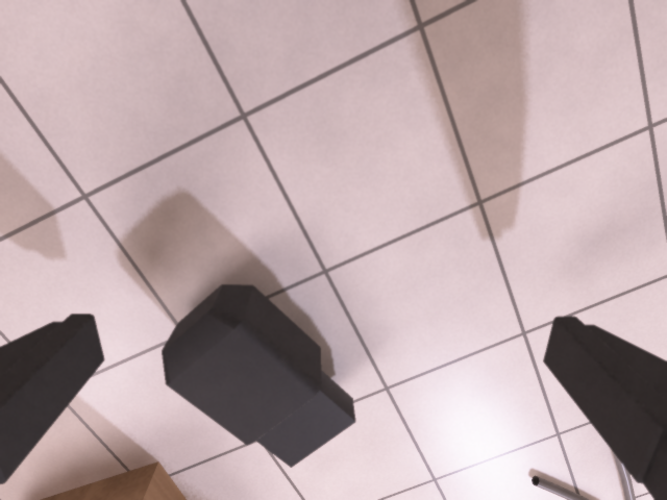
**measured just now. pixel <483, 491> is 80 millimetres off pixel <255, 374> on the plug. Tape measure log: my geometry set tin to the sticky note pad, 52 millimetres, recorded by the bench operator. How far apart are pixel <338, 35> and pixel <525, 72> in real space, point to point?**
Straight line: 34 millimetres.

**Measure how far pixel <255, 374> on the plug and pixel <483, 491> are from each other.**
No need to estimate: it's 80 millimetres.

